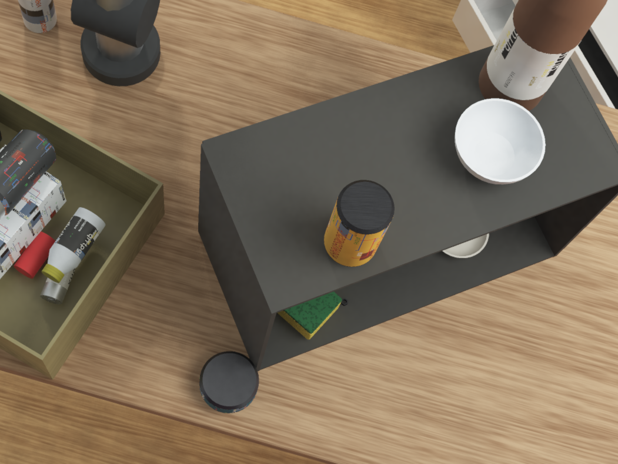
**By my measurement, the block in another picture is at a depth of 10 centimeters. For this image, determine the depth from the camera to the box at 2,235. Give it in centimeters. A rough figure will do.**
approx. 146 centimeters

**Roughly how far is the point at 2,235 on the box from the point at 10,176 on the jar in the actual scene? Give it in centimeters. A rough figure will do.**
approx. 9 centimeters

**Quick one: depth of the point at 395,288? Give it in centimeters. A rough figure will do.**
approx. 160 centimeters

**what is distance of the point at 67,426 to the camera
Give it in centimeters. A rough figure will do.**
approx. 236 centimeters

